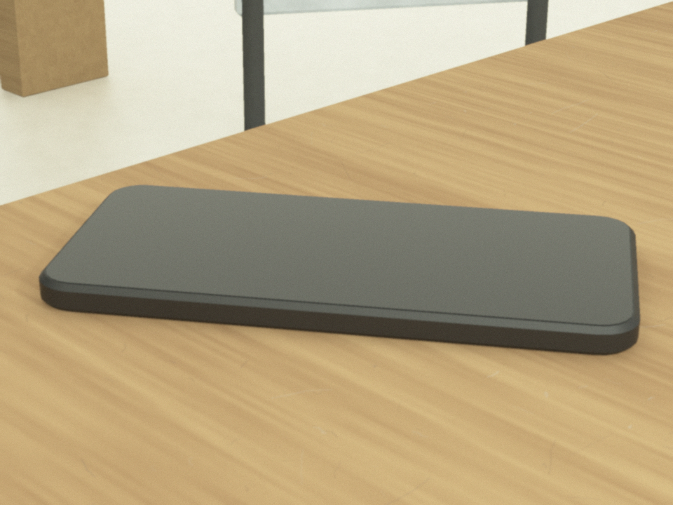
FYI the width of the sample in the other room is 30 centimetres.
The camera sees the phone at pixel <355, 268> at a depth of 38 centimetres.
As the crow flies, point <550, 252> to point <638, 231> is 5 centimetres.
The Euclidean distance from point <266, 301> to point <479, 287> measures 6 centimetres.
